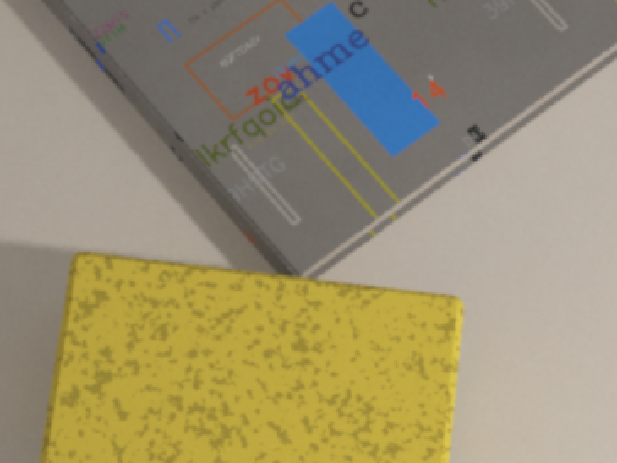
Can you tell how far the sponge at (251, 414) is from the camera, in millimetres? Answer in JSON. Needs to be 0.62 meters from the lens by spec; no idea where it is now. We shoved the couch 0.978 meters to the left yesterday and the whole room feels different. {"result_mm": 760}
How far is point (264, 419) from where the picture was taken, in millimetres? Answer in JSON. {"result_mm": 759}
